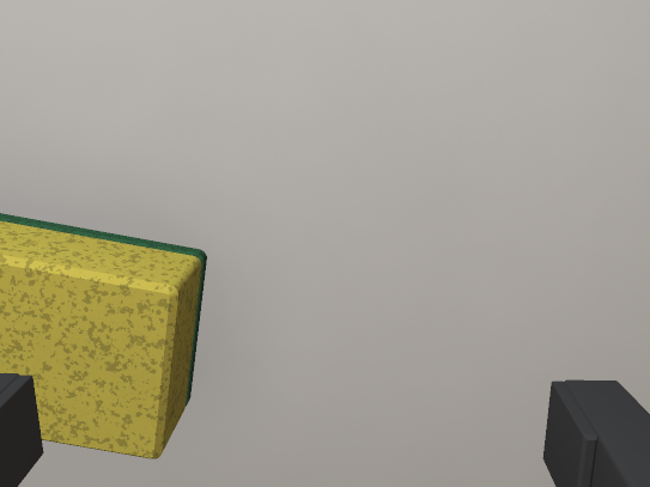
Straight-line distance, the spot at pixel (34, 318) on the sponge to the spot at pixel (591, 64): 186mm.
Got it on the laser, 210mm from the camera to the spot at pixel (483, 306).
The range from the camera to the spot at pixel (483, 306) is 210mm.
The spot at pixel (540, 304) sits 208mm from the camera.
